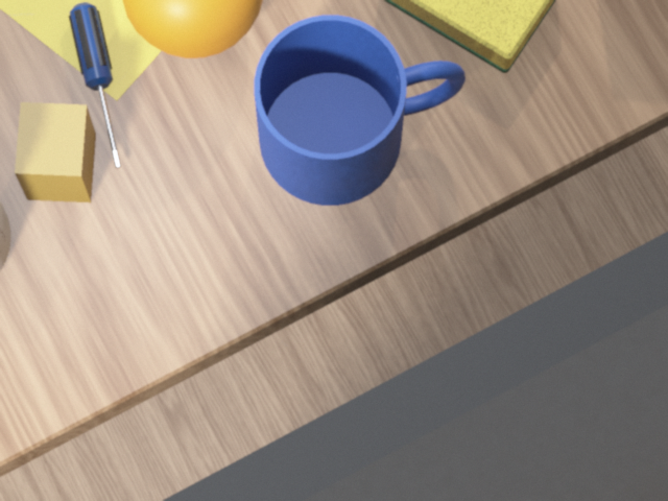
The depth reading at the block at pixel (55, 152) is 4 ft.
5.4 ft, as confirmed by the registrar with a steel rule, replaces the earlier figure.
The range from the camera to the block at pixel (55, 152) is 5.4 ft.
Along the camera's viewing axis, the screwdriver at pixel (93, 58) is 5.6 ft out.
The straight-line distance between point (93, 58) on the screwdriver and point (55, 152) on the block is 0.3 ft.
